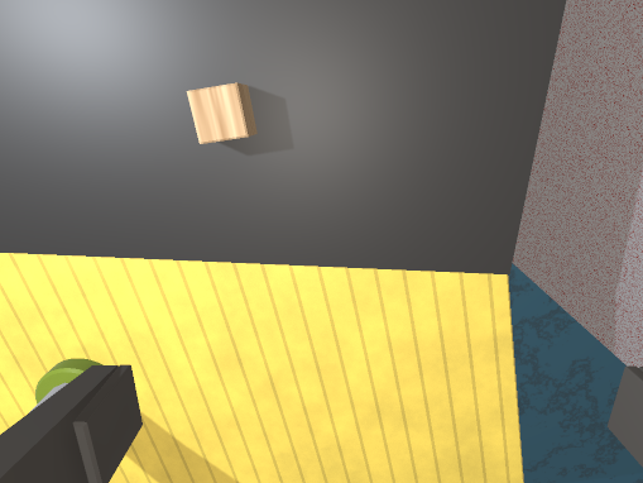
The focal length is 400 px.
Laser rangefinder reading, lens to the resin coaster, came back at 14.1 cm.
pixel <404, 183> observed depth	36 cm.
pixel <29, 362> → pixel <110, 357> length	9.2 cm.
